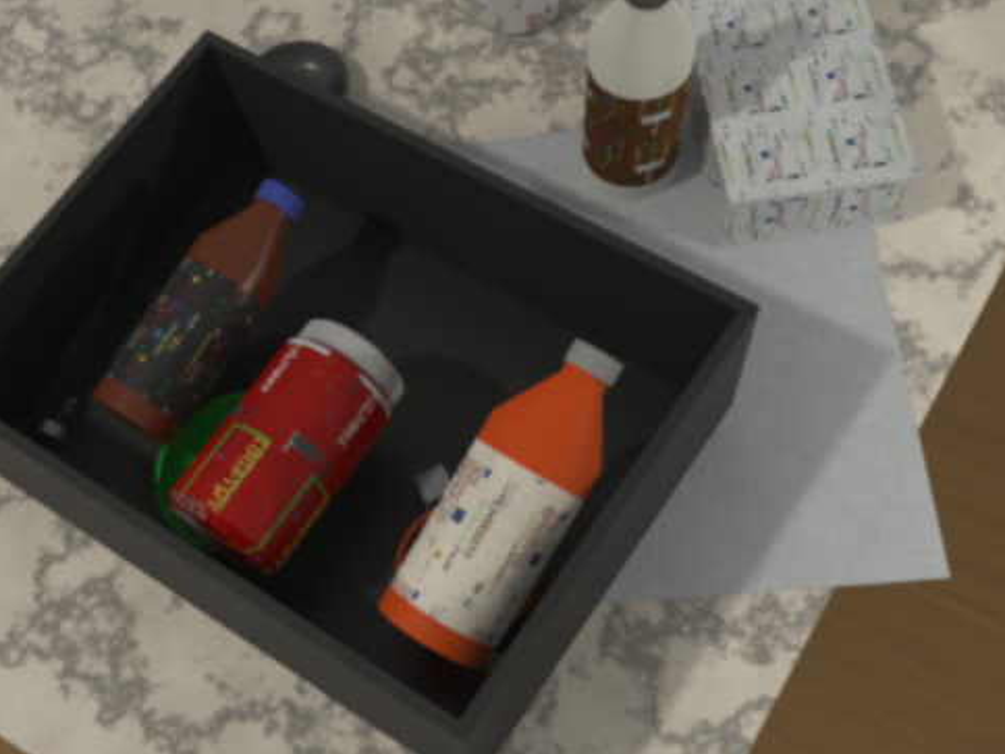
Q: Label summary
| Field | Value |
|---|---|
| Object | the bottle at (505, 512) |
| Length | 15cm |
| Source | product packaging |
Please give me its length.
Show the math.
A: True size = 15.0 cm (your figure)
No estimate is needed, so the answer is 15.0 cm.
